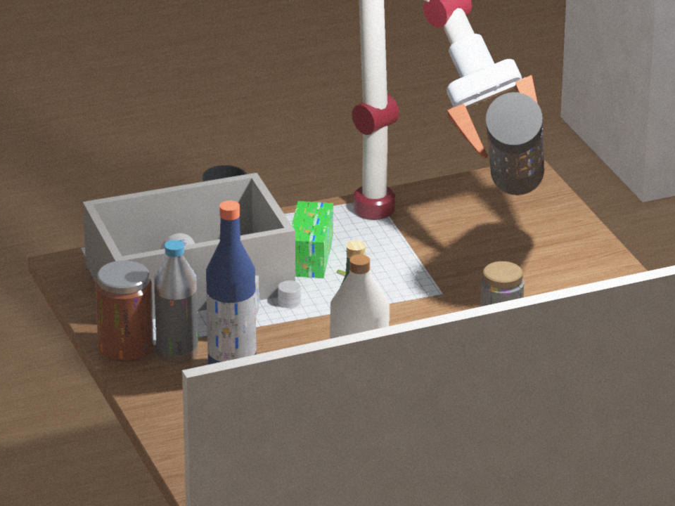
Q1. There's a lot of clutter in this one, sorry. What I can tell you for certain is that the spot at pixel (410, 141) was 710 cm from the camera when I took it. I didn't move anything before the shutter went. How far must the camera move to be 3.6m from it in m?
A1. 3.5m

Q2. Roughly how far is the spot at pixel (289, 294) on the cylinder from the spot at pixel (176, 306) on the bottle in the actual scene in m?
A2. 0.25m

